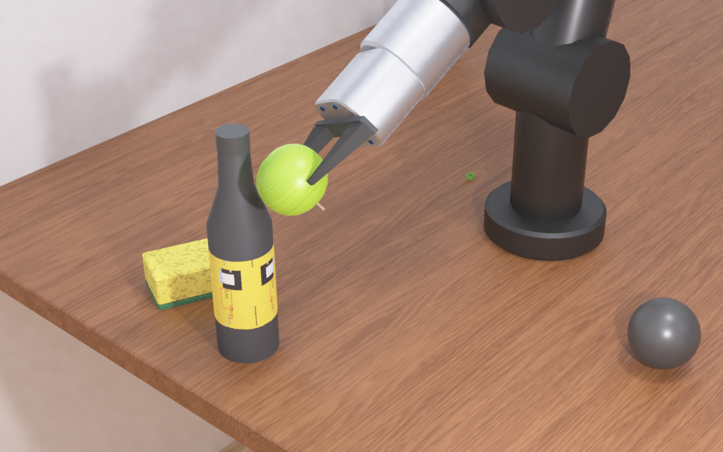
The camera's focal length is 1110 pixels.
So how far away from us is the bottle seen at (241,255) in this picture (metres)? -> Approx. 0.995 metres
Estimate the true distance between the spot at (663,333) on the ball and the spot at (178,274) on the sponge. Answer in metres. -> Approx. 0.475 metres
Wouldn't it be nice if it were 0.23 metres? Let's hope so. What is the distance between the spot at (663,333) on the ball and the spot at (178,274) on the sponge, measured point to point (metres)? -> Approx. 0.475 metres
